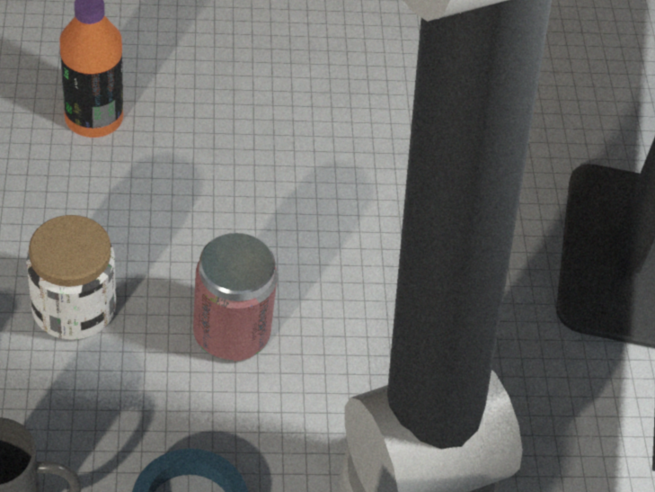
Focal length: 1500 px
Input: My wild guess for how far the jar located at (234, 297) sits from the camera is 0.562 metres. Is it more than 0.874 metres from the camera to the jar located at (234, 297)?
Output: Yes.
